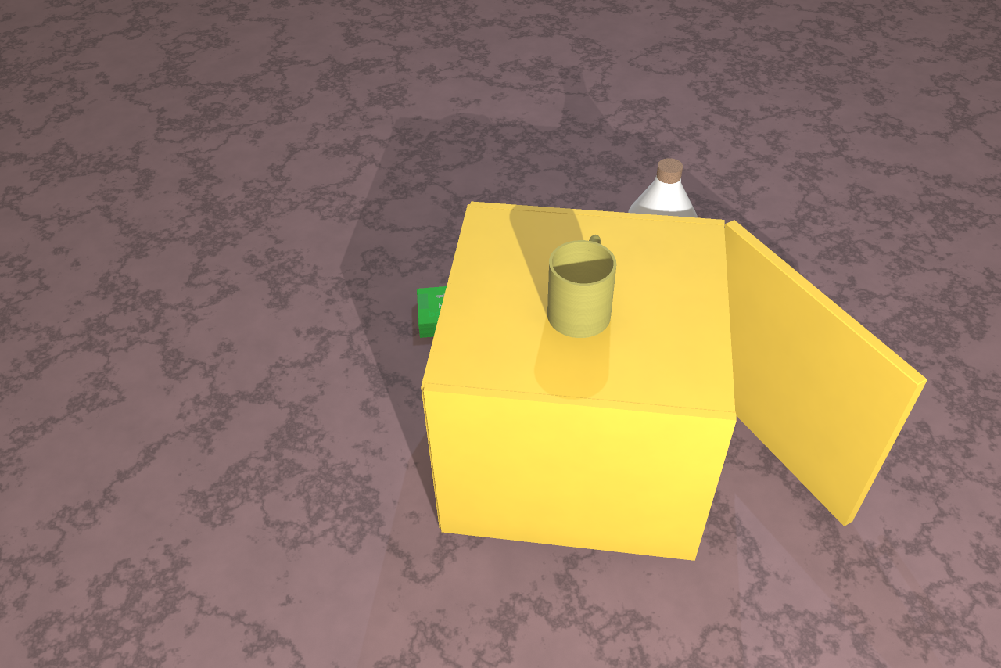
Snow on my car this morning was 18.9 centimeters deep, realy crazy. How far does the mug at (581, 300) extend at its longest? 10.1 centimeters
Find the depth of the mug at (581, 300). 87.8 centimeters
